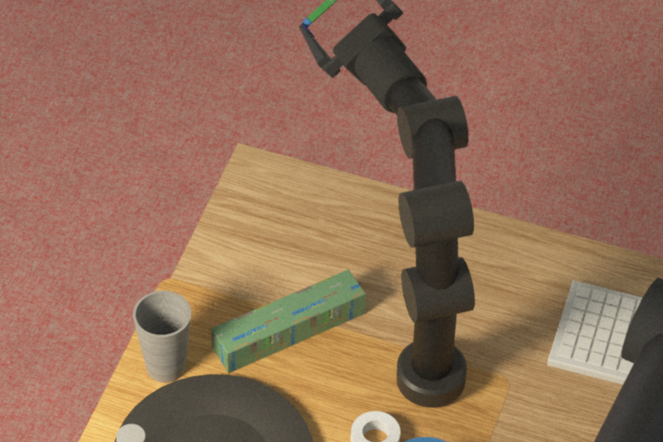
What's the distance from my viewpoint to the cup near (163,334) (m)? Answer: 2.86
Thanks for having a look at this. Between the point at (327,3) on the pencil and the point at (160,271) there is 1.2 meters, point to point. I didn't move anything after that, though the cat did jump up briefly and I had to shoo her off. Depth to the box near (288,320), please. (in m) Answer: 2.84
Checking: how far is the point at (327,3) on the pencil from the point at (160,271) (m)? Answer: 1.2
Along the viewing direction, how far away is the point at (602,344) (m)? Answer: 2.86
